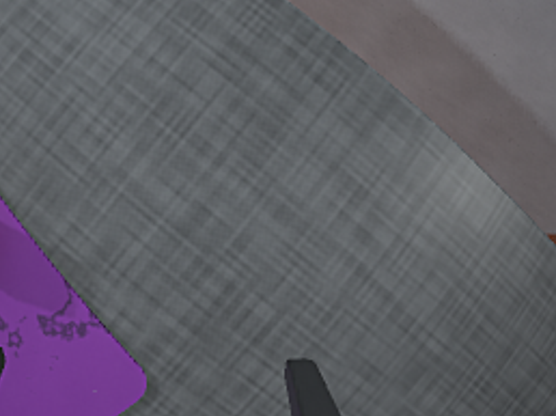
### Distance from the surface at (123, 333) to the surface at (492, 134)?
642 mm

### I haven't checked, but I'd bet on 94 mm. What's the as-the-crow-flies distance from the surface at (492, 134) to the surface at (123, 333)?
642 mm

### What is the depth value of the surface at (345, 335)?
235 mm

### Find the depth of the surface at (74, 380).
213 mm

